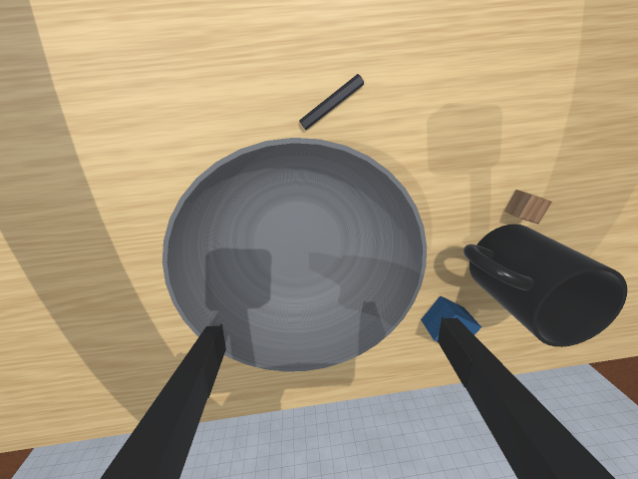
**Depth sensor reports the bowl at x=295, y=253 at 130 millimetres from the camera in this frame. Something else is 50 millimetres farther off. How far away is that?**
180 millimetres

